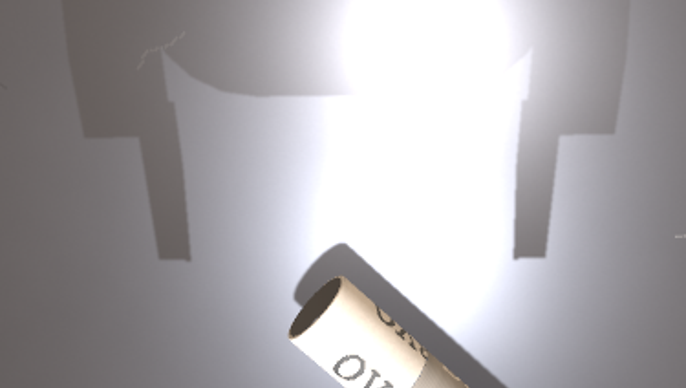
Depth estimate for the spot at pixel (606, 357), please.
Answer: 23 cm
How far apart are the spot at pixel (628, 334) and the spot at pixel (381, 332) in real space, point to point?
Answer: 6 cm
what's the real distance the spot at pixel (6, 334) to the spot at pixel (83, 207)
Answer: 3.9 cm
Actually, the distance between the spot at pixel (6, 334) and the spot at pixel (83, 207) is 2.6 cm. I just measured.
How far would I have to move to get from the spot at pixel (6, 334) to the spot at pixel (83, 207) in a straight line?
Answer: 2.6 cm
